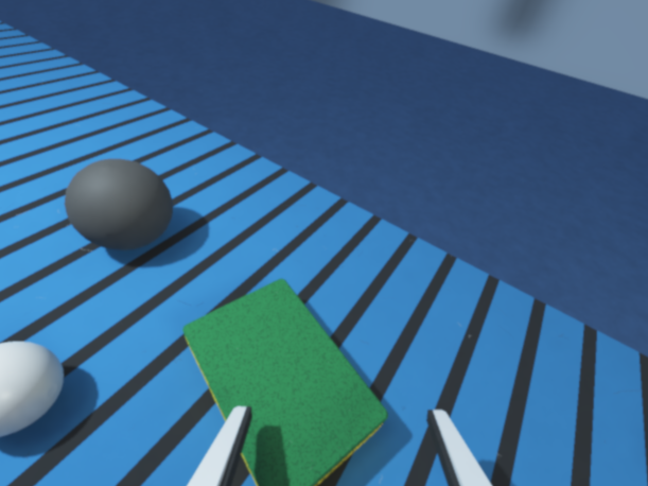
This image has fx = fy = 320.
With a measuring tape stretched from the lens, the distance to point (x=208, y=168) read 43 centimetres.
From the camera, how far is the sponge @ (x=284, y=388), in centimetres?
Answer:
The distance between the lens and the sponge @ (x=284, y=388) is 21 centimetres.
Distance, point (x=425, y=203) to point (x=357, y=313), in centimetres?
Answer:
The straight-line distance between point (x=425, y=203) and point (x=357, y=313) is 176 centimetres.
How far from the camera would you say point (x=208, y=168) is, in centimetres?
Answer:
Relative to the camera, point (x=208, y=168) sits at a depth of 43 centimetres.
